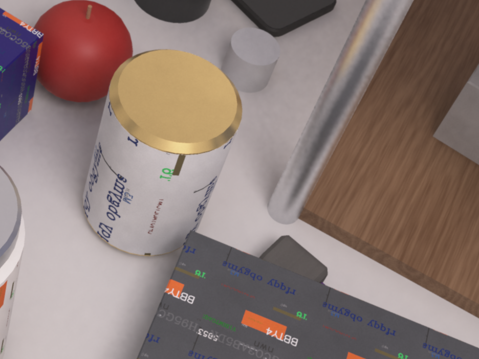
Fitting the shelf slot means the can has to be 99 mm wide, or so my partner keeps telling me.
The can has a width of 72 mm.
